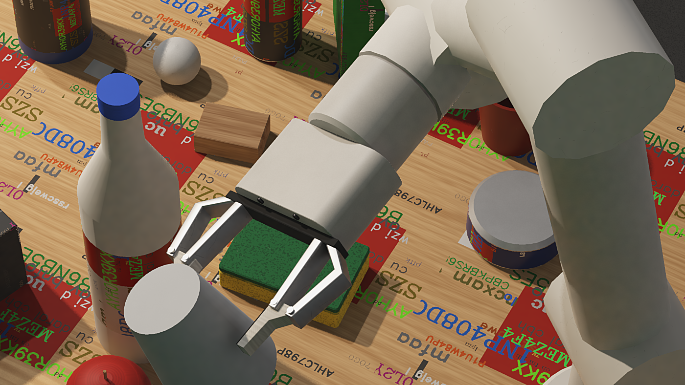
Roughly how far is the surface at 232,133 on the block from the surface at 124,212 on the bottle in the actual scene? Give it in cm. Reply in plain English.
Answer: The distance is about 28.7 cm.
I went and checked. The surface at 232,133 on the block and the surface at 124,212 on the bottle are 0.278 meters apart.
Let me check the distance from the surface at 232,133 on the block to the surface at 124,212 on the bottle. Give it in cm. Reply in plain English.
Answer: 27.8 cm, going by the figure you gave.
